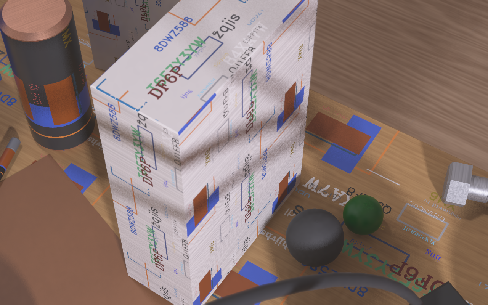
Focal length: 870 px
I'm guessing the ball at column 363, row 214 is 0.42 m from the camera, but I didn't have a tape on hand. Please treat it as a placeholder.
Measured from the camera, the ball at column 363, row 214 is 0.65 m away.
